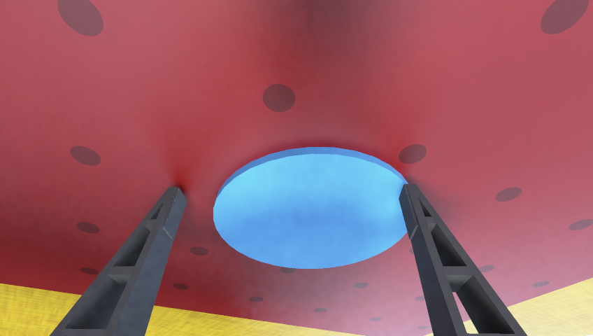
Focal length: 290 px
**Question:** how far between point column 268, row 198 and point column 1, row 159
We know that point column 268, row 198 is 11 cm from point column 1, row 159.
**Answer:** 11 cm

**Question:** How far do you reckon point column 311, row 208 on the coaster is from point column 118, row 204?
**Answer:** 9.4 cm

